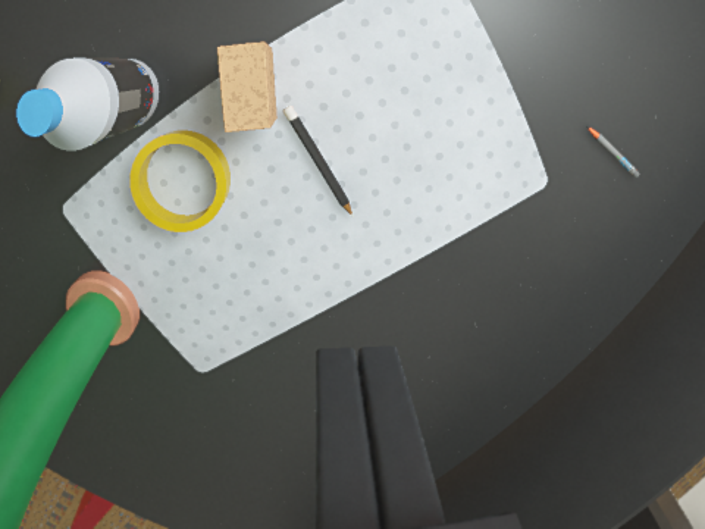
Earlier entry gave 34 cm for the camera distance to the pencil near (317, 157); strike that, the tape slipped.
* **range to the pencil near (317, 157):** 37 cm
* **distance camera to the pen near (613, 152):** 40 cm
